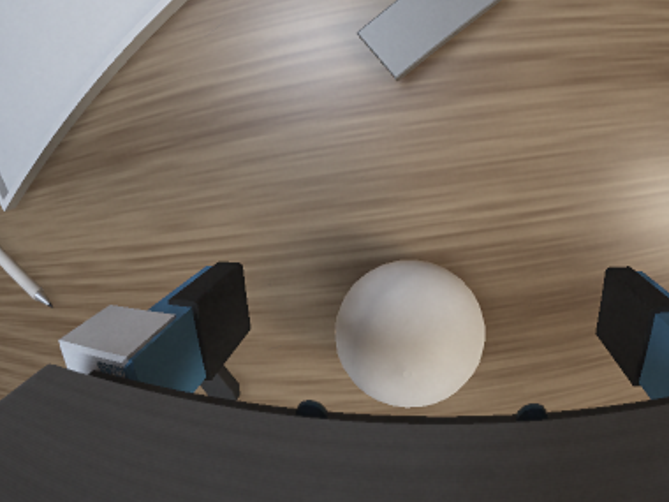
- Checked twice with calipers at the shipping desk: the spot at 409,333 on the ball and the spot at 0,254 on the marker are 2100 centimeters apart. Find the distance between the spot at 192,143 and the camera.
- roughly 22 centimeters
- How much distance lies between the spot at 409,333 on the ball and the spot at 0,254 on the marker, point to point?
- Roughly 30.9 centimeters. The 2100 centimeters figure must have the wrong number or unit.
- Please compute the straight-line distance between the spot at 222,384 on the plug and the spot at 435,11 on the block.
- roughly 23 centimeters
